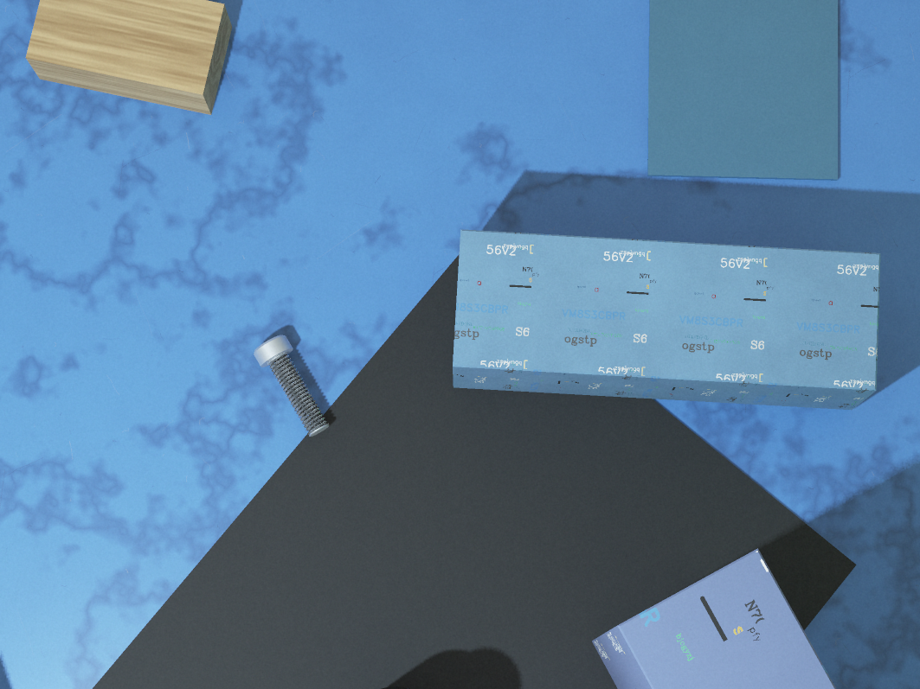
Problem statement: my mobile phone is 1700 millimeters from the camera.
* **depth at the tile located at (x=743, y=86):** 1248 millimeters
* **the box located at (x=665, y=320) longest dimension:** 202 millimeters
